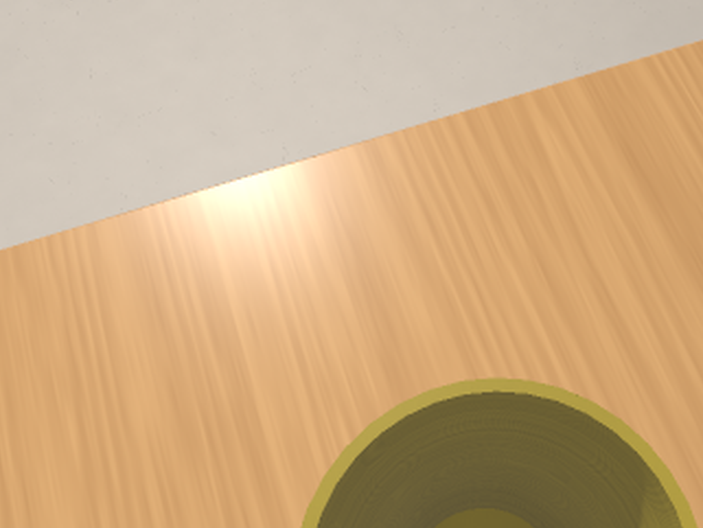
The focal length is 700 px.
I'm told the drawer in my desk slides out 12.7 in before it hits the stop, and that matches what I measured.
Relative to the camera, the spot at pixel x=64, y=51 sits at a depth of 55.7 in.
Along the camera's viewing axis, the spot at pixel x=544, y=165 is 11.3 in out.
